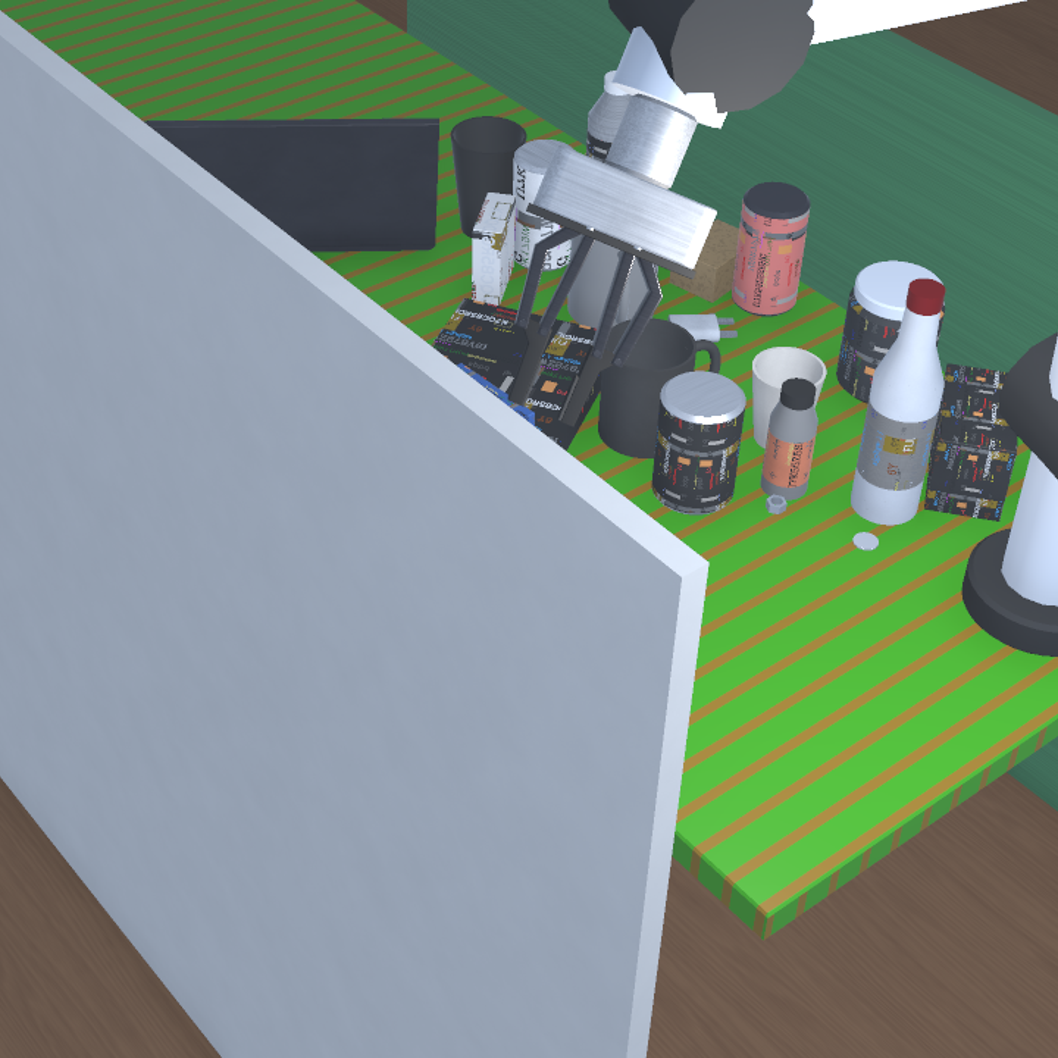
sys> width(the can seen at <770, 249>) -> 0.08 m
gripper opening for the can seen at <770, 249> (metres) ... 0.08
